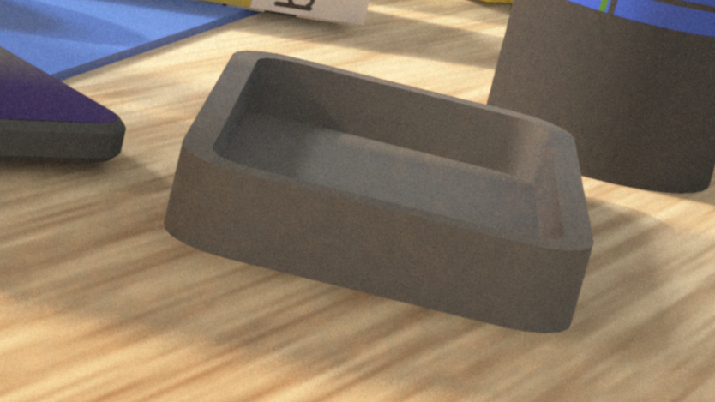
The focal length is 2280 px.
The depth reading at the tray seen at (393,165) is 0.5 m.
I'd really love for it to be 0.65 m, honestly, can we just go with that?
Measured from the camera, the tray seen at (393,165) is 0.5 m away.
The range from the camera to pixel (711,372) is 0.42 m.
